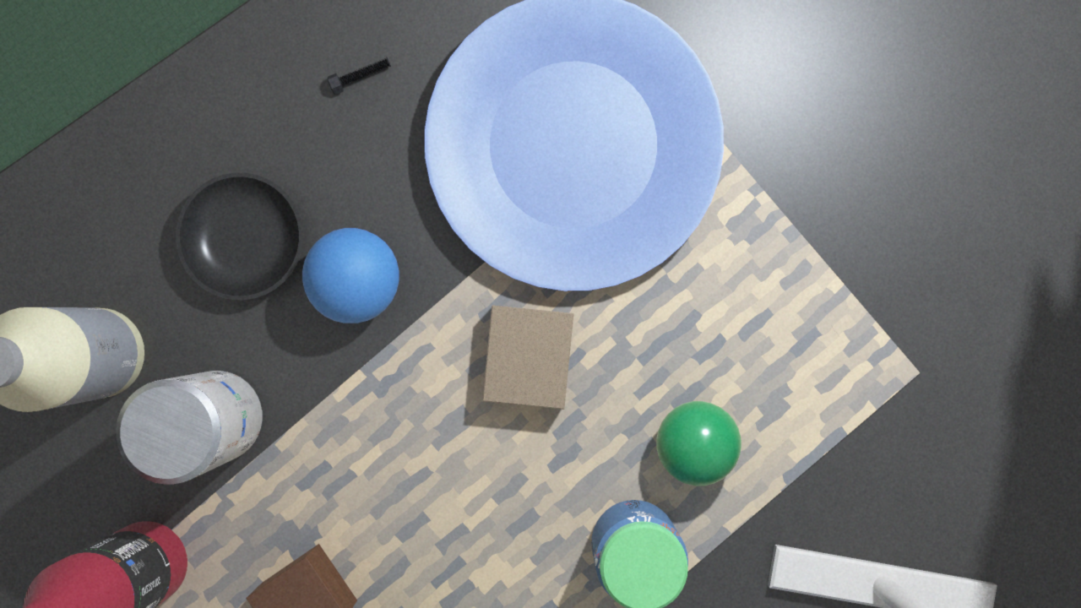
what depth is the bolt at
87.8 cm or so.

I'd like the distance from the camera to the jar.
Somewhere near 78.7 cm.

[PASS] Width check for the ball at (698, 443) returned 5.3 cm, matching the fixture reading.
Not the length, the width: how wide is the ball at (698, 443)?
5.3 cm

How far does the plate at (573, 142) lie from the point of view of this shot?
Depth: 81.2 cm.

